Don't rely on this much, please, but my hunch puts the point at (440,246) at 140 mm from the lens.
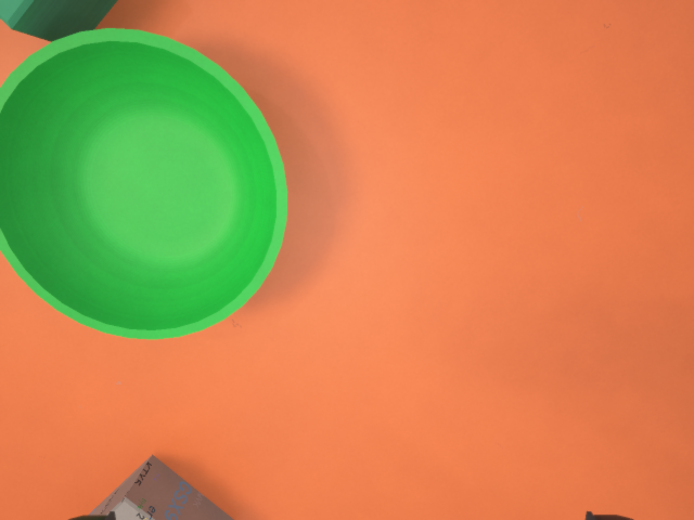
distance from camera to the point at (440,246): 157 mm.
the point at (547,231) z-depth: 155 mm.
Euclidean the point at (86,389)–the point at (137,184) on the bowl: 80 mm.
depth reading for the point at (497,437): 175 mm.
